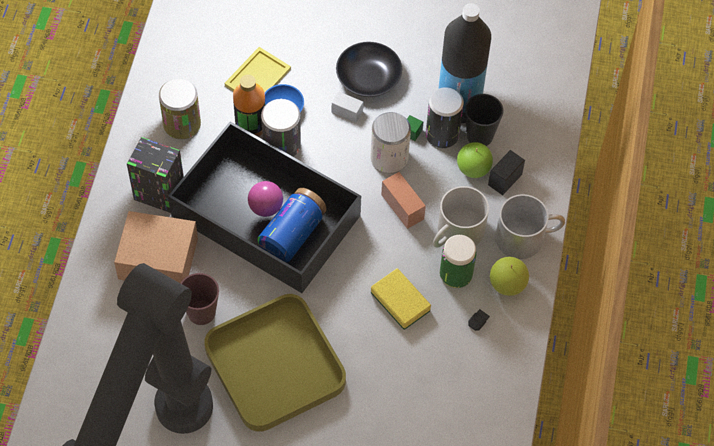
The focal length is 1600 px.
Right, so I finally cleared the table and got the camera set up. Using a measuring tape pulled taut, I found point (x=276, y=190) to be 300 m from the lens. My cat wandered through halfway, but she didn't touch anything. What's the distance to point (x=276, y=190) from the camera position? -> That 300 m doesn't fit this picture. I'd estimate 299 cm.
